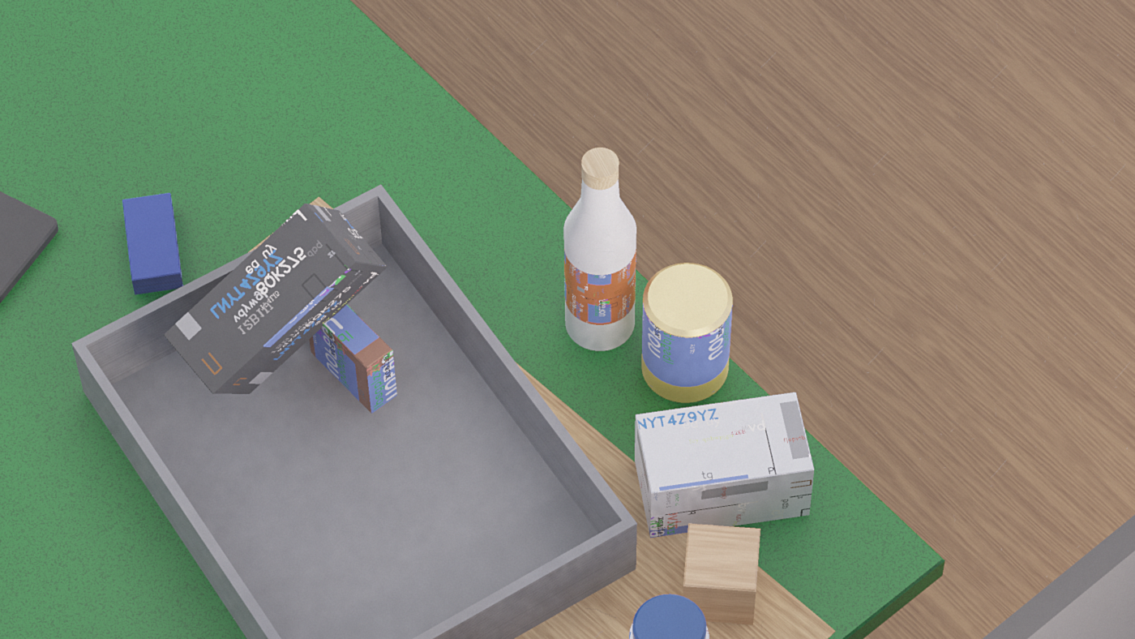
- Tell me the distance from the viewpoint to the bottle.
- ~2.65 meters
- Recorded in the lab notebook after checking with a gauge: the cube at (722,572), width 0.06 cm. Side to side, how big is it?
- It looks closer to 0.06 meters, so I'd double-check that 0.06 cm.
